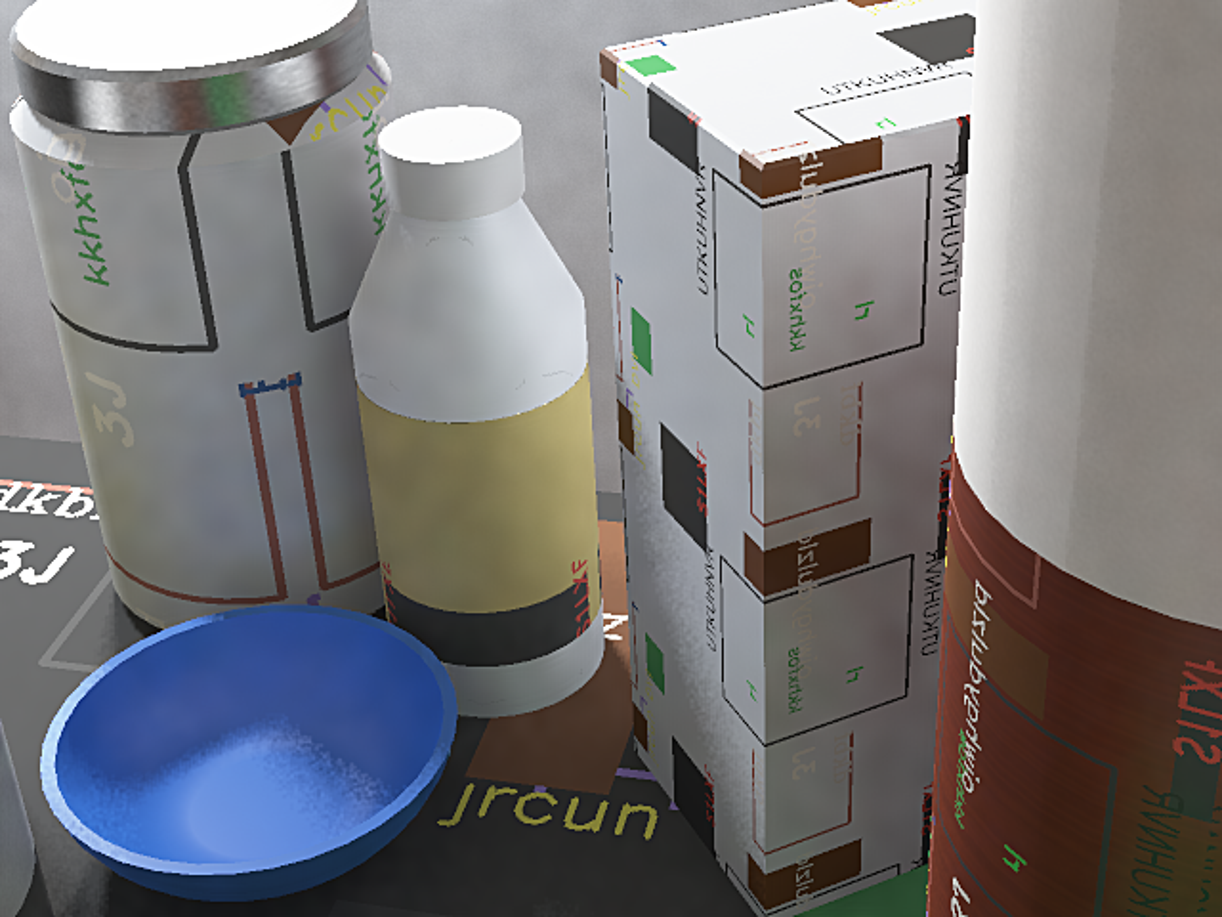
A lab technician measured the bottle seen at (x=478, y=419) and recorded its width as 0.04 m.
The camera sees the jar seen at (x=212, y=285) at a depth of 0.34 m.
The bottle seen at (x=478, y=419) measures 0.04 m across.
